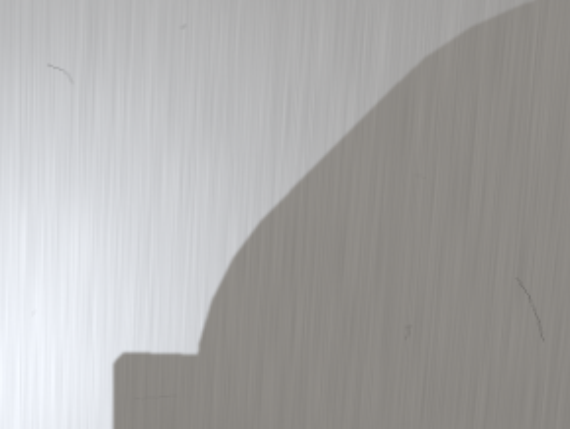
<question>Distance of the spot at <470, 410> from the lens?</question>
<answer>roughly 16.7 cm</answer>
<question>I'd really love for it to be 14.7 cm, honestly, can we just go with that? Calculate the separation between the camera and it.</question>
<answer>roughly 16.7 cm</answer>
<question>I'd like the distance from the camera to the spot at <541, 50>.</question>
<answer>roughly 15.4 cm</answer>
